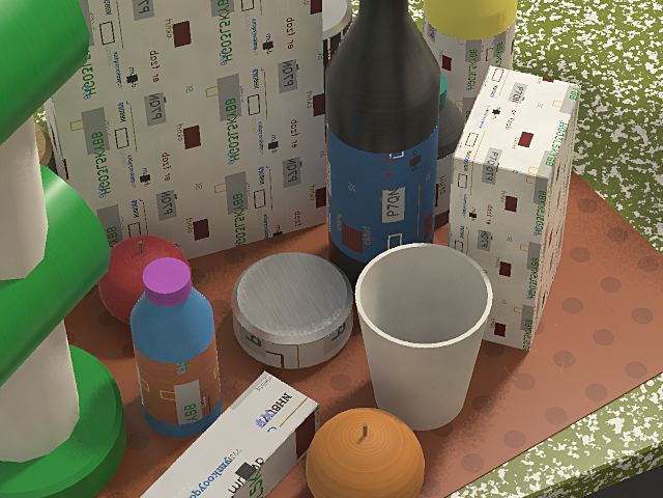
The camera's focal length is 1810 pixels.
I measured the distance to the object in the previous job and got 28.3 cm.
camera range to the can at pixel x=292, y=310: 125 cm
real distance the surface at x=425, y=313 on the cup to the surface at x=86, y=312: 24.8 cm
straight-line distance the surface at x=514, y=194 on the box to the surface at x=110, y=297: 29.5 cm
